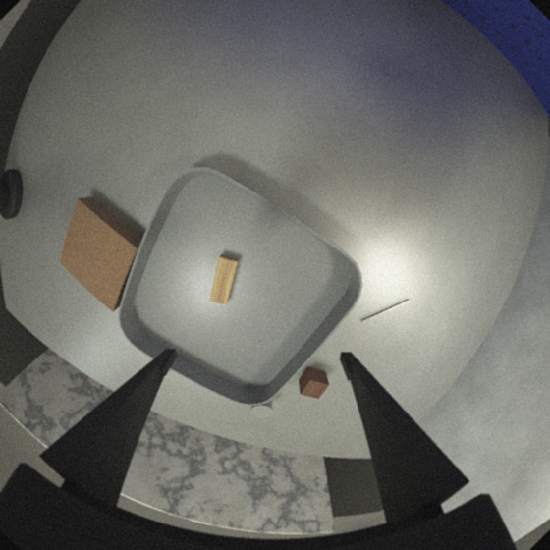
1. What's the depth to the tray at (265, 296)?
roughly 10 in
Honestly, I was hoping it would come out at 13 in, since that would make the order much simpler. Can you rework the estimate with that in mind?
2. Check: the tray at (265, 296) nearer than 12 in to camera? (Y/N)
Y
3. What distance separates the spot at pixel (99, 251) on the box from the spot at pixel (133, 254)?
roughly 2 in
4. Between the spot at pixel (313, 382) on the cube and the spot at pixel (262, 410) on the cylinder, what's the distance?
roughly 3.2 in
